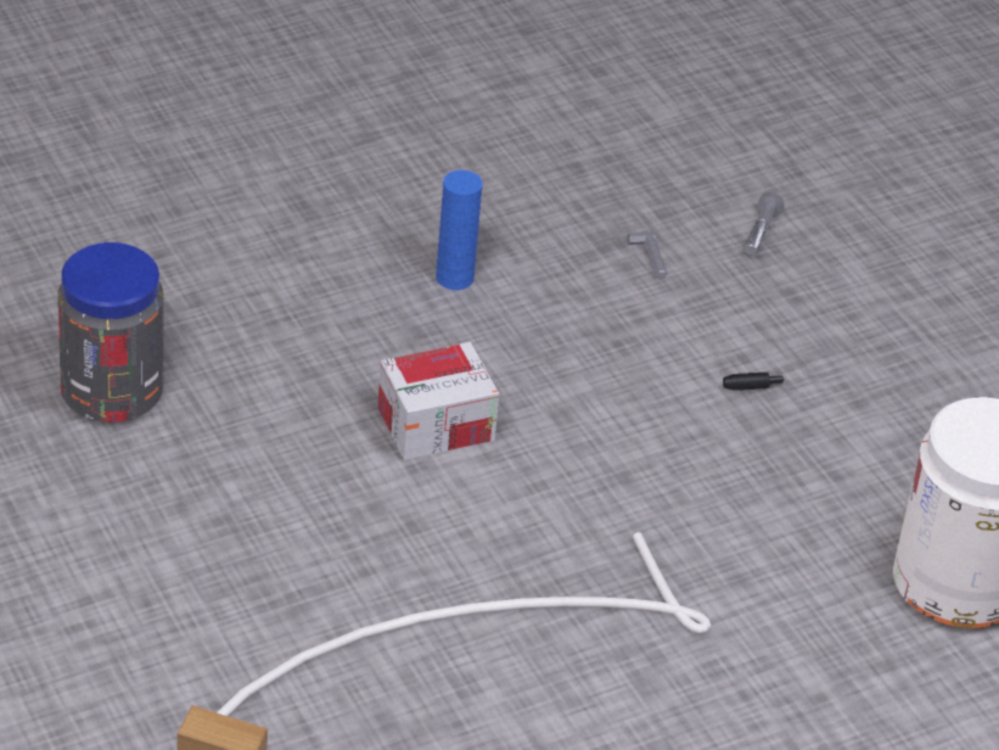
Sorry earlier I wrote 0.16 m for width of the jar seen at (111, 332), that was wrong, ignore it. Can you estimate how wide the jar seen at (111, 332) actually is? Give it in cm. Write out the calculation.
Depth: about 200.8 cm
Edge pixels: (59, 332), (162, 332)
Size in pixels = 162 - 59 = 103 px
Focal length: about 2980 px
Real size = depth * size in pixels / focal length = 200.8 * 103 / 2980 = 6.9 cm
